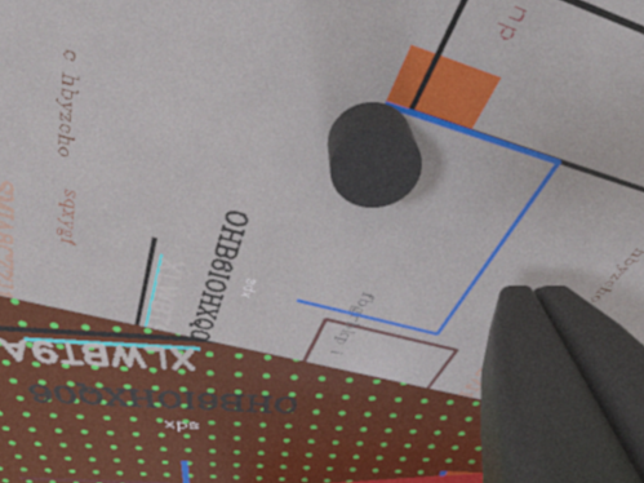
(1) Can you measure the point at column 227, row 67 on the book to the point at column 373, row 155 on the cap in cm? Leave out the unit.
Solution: 3.4
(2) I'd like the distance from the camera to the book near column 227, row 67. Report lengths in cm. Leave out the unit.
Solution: 10.2
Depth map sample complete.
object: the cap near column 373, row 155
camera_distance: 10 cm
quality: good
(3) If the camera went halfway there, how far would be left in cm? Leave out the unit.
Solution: 5
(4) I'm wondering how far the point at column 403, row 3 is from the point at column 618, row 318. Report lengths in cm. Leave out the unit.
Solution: 10.9
